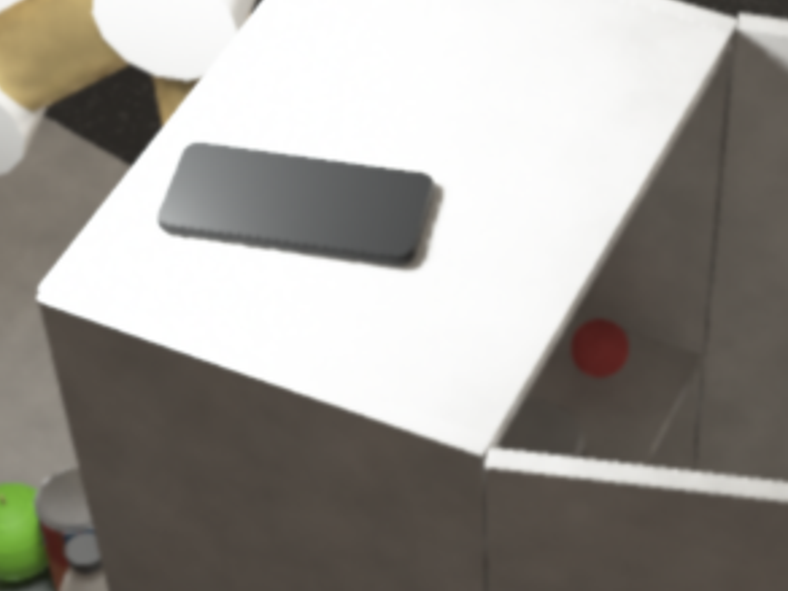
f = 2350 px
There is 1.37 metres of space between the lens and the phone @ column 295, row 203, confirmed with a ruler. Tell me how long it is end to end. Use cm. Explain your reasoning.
Depth = 137.0 cm (given)
Edge pixels: (167, 184), (424, 220)
Size in pixels = √((424 - 167)² + (220 - 184)²) = 260 px
Actual size = depth × size in pixels / focal length = 137.0 × 260 / 2350 = 15.2 cm
